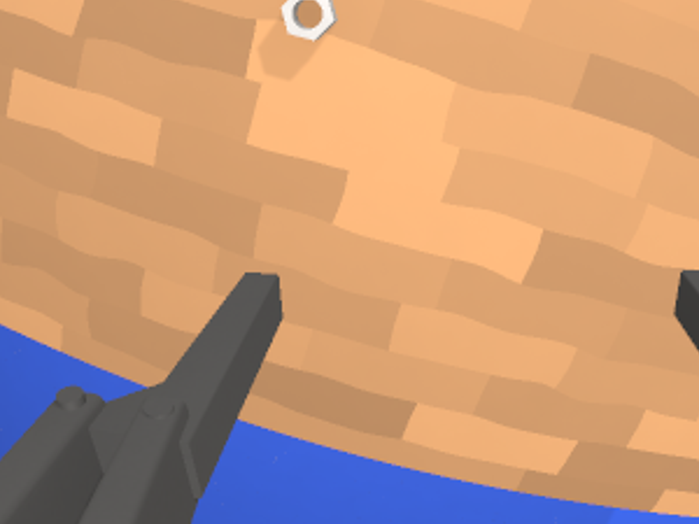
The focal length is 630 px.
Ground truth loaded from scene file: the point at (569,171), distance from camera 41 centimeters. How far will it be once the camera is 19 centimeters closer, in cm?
22 centimeters
